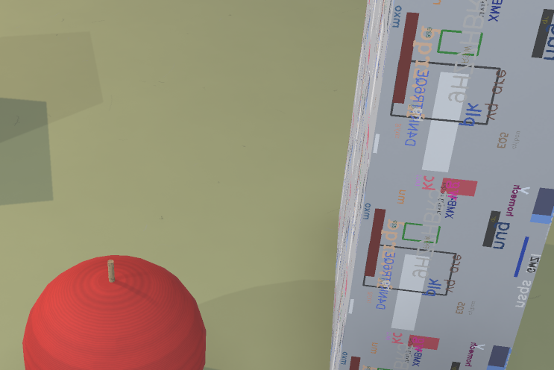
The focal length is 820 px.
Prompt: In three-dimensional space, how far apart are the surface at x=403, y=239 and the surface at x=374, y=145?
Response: ~3.9 centimeters

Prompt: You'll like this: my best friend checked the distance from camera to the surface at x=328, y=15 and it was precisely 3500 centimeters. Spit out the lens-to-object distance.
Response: It looks closer to 79.5 centimeters, so I'd double-check that 3500 centimeters.

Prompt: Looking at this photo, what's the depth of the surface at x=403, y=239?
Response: ~28.7 centimeters

